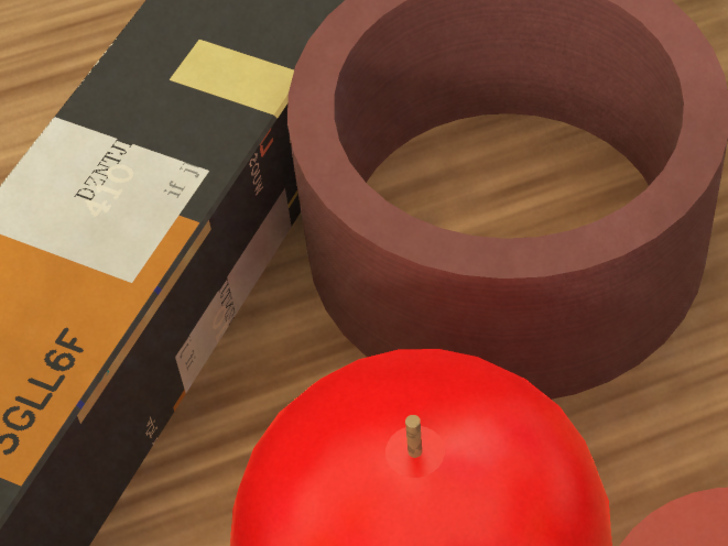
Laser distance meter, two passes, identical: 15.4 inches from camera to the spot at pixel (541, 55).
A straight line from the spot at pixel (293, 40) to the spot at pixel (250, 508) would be 5 inches long.
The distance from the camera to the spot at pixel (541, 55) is 15.4 inches.
